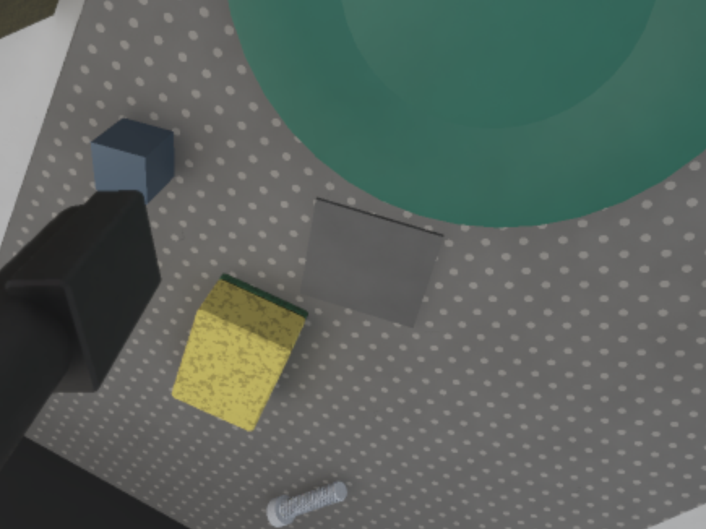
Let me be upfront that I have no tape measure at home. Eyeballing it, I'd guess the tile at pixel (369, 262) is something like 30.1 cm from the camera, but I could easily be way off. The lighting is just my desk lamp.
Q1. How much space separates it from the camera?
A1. 39.8 cm

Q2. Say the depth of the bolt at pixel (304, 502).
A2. 56.8 cm

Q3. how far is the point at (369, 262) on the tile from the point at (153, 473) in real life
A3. 37.6 cm

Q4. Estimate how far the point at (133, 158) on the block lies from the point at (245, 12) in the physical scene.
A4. 11.1 cm

